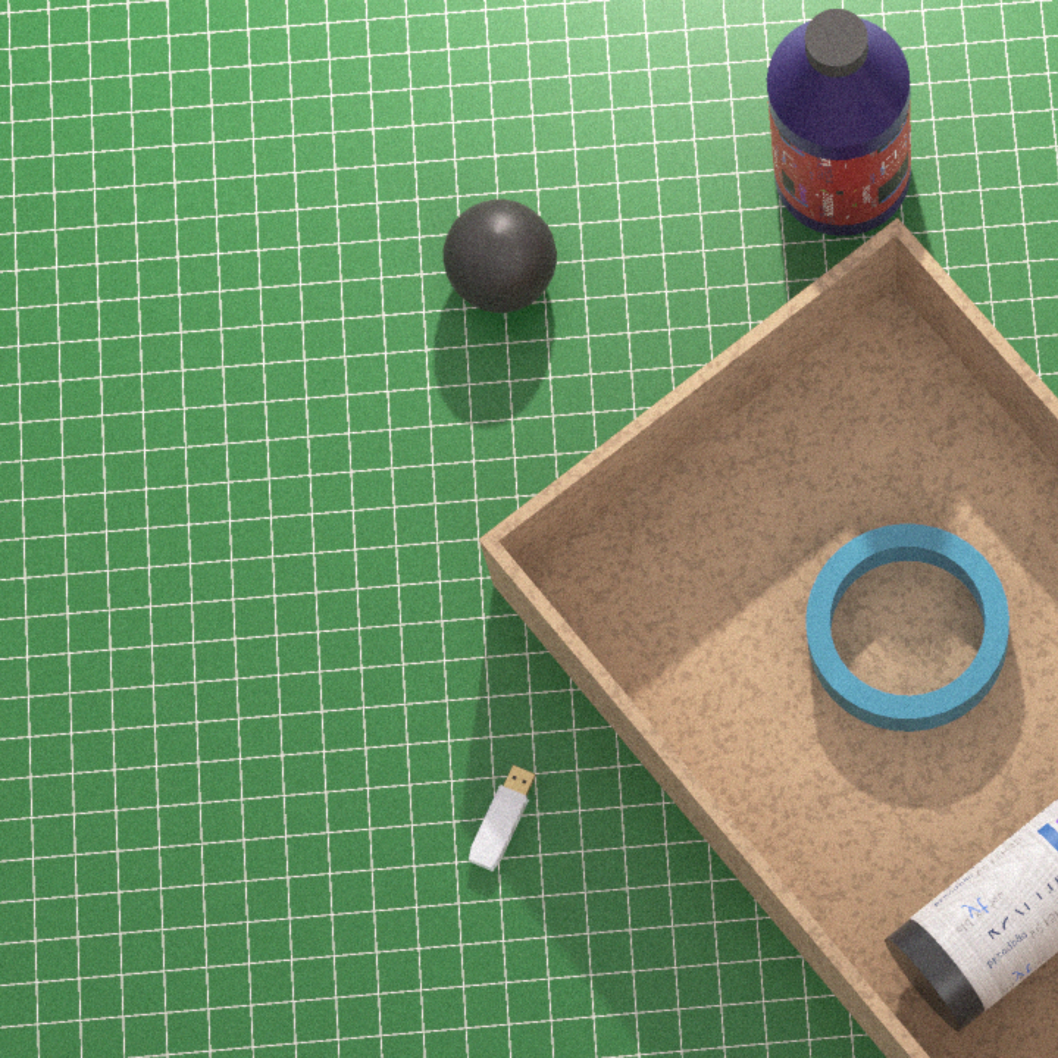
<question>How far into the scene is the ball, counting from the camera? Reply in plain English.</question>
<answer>Maybe 216 cm.</answer>
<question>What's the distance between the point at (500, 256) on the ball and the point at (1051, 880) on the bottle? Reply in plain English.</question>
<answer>Straight line: 42 cm.</answer>
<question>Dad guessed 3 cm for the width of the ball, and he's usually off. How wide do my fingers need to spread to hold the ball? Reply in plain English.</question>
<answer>My estimate is 6 cm.</answer>
